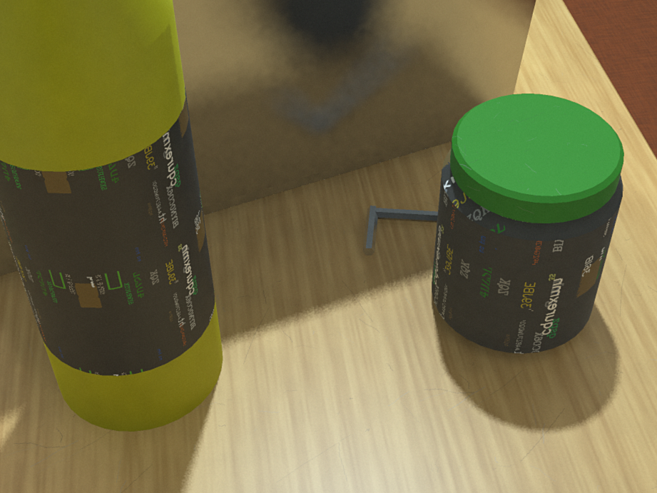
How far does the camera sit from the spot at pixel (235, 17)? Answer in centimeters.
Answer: 43.5 centimetres
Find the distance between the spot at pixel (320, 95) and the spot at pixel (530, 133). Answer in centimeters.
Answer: 12.1 centimetres
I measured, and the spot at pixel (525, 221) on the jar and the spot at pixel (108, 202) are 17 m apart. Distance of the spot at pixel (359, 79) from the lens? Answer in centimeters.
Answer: 49.7 centimetres
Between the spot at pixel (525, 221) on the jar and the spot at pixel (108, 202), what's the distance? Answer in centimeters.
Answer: It looks closer to 16.6 centimetres, so I'd double-check that 17 m.
